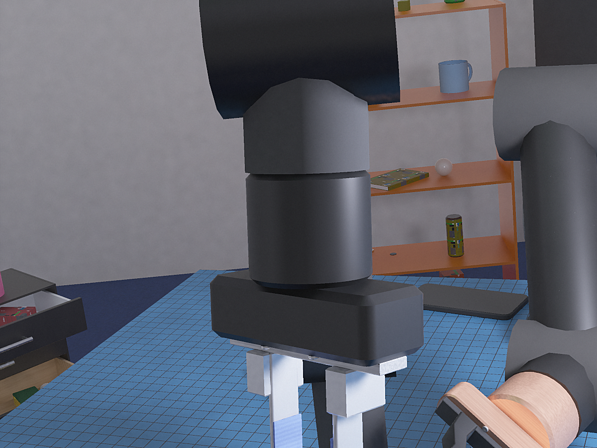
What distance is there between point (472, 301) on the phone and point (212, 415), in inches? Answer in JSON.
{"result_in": 16.2}
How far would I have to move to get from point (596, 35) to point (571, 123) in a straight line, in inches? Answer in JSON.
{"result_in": 90.7}
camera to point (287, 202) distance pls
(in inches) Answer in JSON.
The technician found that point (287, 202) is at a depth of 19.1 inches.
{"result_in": 19.1}
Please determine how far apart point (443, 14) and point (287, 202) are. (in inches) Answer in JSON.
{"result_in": 146.4}
